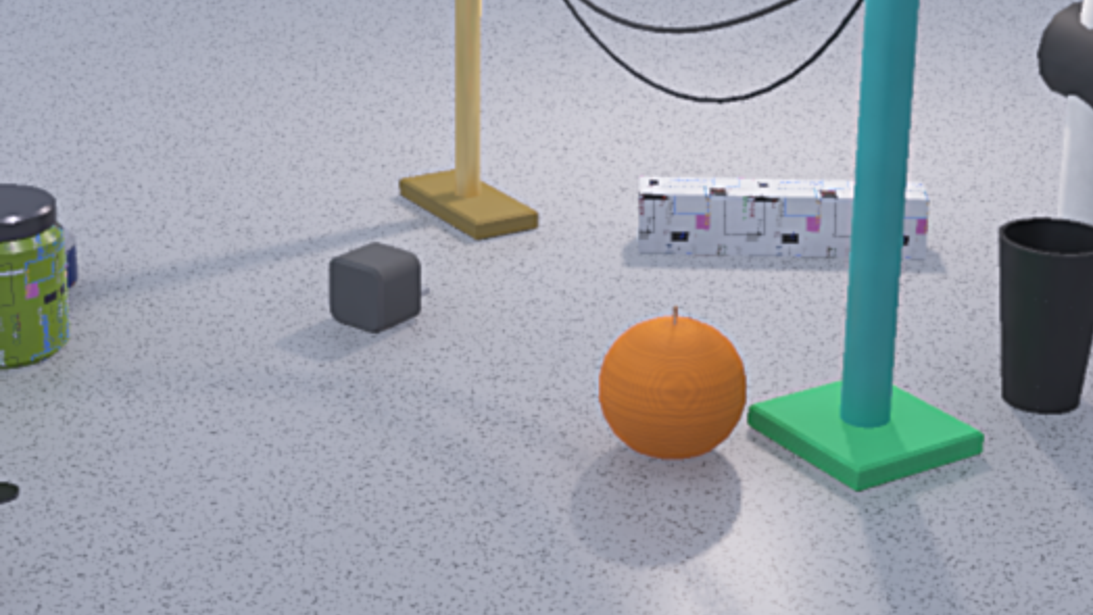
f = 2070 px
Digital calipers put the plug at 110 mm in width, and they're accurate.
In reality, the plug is 110 mm wide.
